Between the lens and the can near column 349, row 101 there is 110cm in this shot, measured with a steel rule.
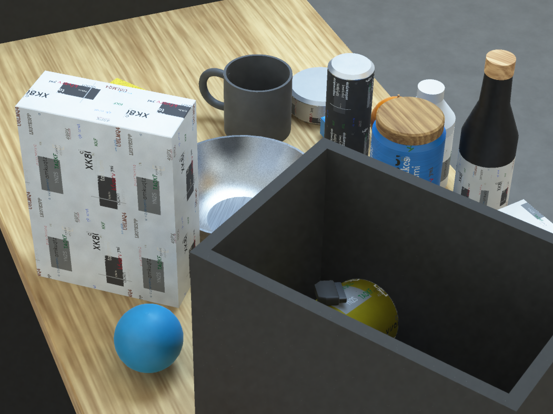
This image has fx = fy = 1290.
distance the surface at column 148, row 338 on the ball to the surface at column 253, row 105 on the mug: 29.8cm.
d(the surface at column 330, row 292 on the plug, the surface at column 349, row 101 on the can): 27.9cm.
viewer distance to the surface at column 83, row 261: 100.9cm.
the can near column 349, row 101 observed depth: 110cm.
